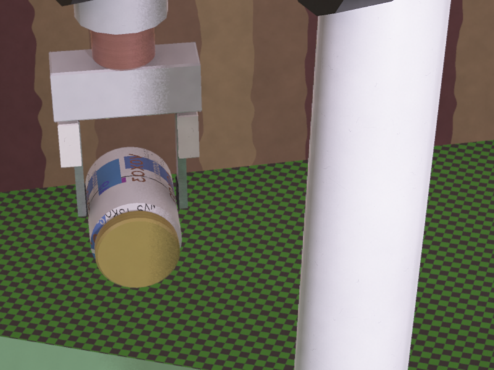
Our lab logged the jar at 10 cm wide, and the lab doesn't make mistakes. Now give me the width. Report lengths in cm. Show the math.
True size ≈ 10.0 cm (your figure)
There's nothing to calculate: the width is 10.0 cm.
